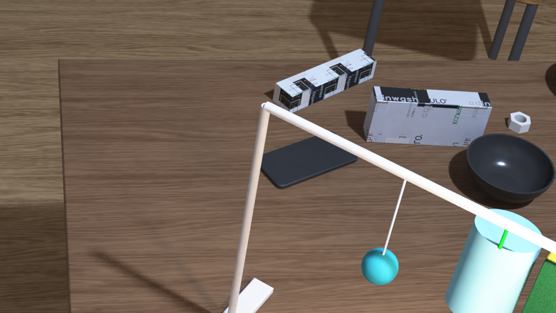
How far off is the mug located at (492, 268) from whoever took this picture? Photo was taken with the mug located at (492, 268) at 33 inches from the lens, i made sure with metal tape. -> 33 inches
